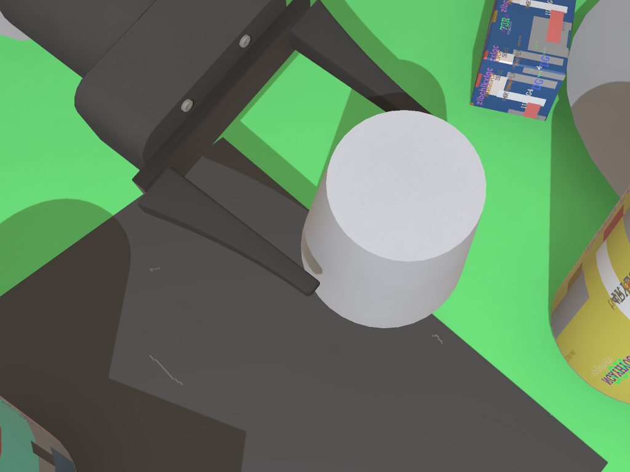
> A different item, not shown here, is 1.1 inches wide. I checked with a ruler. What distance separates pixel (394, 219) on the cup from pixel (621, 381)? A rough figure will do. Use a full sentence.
The segment joining pixel (394, 219) on the cup and pixel (621, 381) has a length of 6 inches.
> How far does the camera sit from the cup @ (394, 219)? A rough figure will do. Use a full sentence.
The range from the camera to the cup @ (394, 219) is 8 inches.
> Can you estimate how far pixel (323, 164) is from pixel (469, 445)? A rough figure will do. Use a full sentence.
The vector from pixel (469, 445) to pixel (323, 164) has a length of 7 inches.
